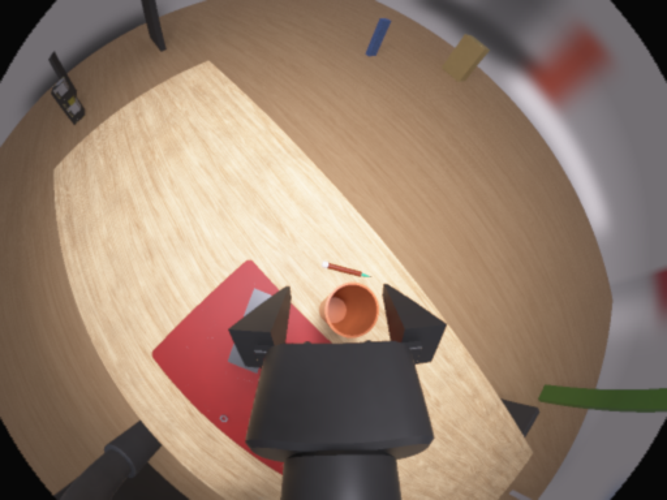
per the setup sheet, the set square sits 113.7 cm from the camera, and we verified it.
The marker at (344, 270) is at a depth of 40.1 cm.
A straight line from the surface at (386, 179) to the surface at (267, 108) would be 87.5 cm long.
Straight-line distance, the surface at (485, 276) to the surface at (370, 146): 111.5 cm.
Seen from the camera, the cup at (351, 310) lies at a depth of 37 cm.
